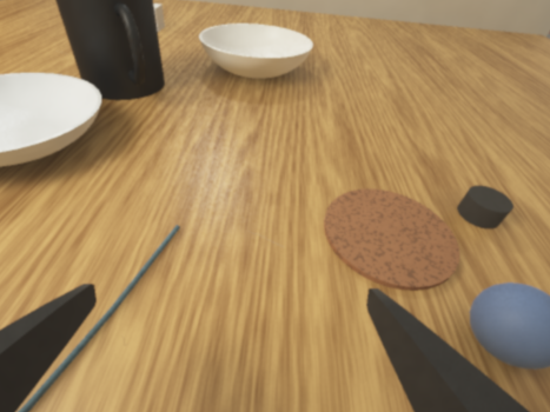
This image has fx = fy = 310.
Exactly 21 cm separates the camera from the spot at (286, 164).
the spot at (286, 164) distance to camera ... 21 cm
